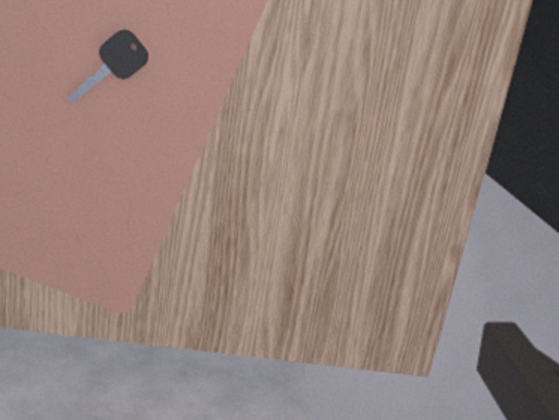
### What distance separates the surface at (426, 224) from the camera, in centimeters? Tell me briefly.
Maybe 38.3 cm.

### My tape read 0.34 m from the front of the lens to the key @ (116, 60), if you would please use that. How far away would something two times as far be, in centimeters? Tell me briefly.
That comes to 68 cm.

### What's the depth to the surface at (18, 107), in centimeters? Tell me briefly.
Depth: 35 cm.

